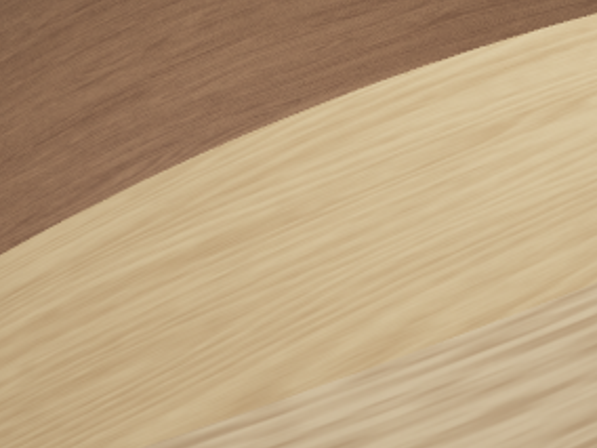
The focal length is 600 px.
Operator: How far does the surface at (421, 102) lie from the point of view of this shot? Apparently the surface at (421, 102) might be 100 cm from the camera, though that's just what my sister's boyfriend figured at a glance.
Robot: 37.9 cm
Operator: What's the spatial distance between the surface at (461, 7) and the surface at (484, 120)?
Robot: 148.3 cm
